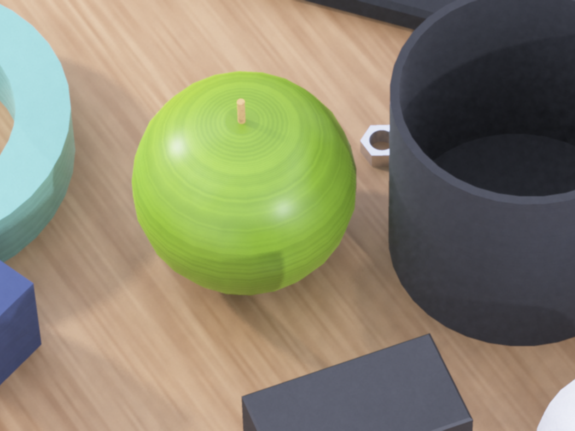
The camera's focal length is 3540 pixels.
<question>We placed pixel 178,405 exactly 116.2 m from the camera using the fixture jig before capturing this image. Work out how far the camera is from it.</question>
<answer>It looks closer to 116.2 cm, so I'd double-check that 116.2 m.</answer>
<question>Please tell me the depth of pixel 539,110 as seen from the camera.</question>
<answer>I'd estimate 120.7 cm.</answer>
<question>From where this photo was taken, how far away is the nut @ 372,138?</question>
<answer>122 cm, roughly.</answer>
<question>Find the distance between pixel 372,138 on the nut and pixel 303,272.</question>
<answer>The distance is about 7.8 cm.</answer>
